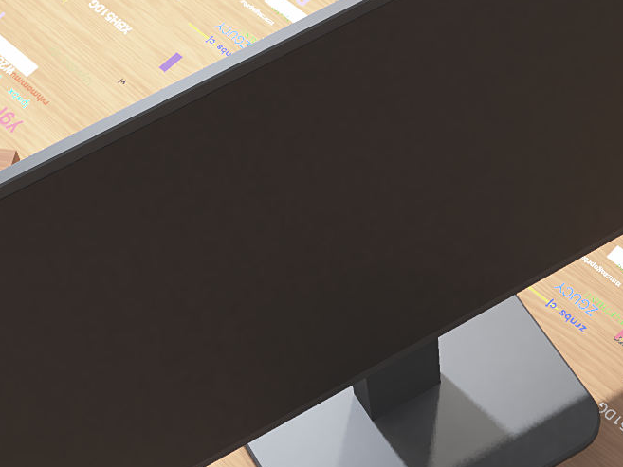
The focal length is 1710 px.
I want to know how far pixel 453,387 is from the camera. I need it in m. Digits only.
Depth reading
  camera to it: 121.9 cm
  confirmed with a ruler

1.219

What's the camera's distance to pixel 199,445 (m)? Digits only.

1.075

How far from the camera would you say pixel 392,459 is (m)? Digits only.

1.195

